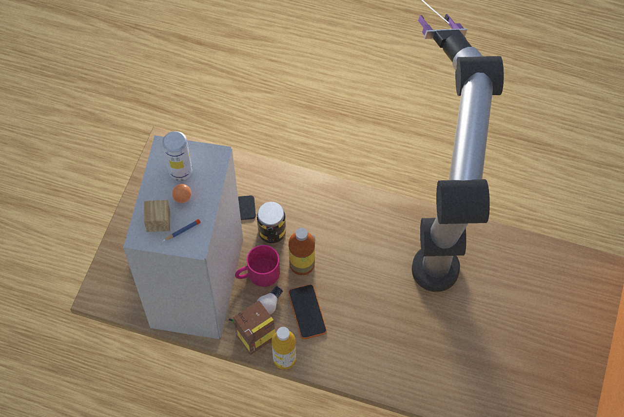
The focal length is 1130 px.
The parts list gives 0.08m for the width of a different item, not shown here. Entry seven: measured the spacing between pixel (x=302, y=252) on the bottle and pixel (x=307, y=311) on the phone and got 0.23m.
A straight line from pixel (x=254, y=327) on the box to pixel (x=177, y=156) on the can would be 0.73m long.
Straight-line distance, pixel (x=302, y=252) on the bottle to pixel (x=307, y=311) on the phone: 0.23m.
